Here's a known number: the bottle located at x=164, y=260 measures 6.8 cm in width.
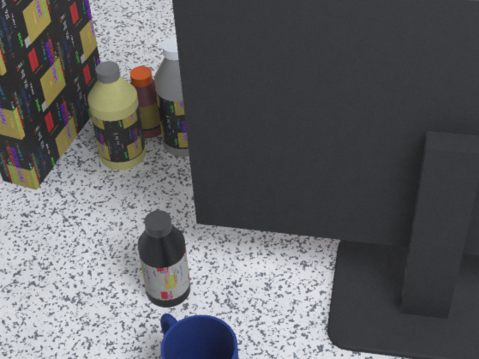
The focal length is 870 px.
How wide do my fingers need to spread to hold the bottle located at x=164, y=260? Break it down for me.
Actual size = 6.8 cm, as given
There's nothing to calculate: the width is 6.8 cm.
